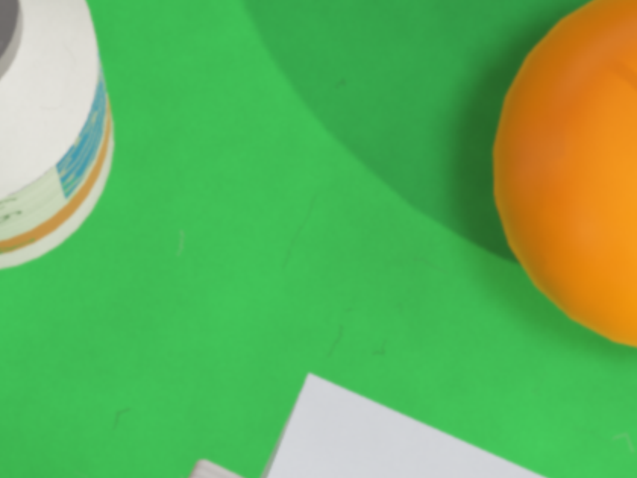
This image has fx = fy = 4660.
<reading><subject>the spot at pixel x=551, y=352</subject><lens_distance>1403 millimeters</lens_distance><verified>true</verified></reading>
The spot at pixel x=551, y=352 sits 1403 millimeters from the camera.
